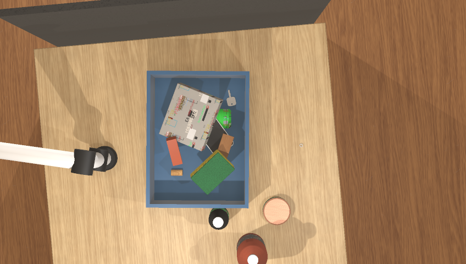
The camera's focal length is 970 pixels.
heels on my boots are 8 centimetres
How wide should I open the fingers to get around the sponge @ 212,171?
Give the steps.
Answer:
Depth ≈ 285.6 cm
Edge pixels: (203, 162), (221, 181)
Size in the image = √((221 − 203)² + (181 − 162)²) = 26 px
True size = depth × size in the image / focal length = 285.6 × 26 / 970 = 7.7 cm
